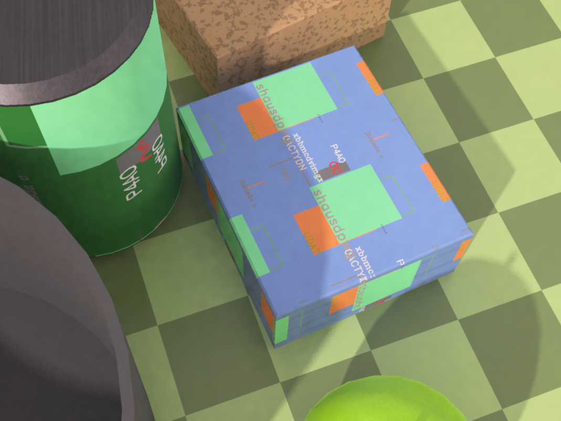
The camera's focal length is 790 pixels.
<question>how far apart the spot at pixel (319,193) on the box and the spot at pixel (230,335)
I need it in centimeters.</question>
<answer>The distance from the spot at pixel (319,193) on the box to the spot at pixel (230,335) is 6.4 centimetres.</answer>
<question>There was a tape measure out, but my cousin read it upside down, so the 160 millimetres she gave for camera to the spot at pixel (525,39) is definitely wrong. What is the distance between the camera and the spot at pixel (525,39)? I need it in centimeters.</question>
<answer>The spot at pixel (525,39) sits 37 centimetres from the camera.</answer>
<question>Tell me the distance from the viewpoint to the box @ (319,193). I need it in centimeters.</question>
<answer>The camera sees the box @ (319,193) at a depth of 28.8 centimetres.</answer>
